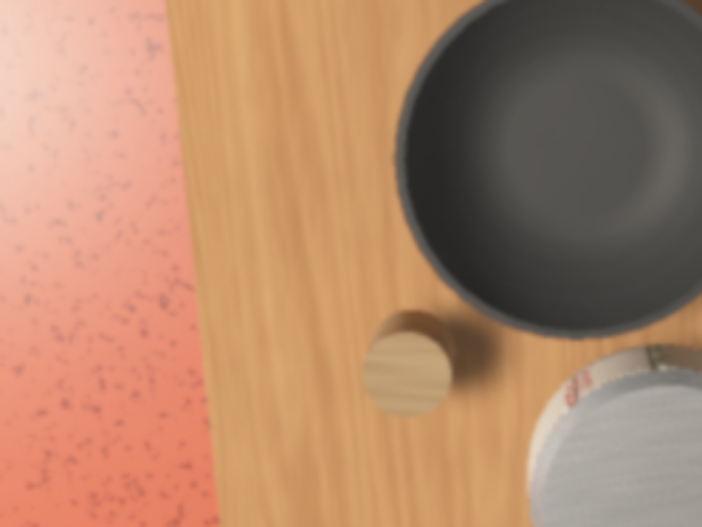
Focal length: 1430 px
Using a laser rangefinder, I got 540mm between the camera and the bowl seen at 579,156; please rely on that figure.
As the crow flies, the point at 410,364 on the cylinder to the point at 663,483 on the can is 106mm.
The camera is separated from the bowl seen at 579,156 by 540mm.
